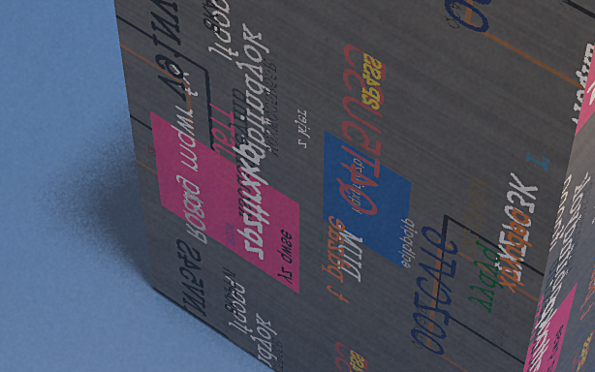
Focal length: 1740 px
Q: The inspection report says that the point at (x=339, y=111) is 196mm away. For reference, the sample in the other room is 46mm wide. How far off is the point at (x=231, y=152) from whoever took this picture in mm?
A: 220
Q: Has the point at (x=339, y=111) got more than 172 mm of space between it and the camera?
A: yep
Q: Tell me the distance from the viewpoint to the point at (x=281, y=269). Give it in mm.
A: 235
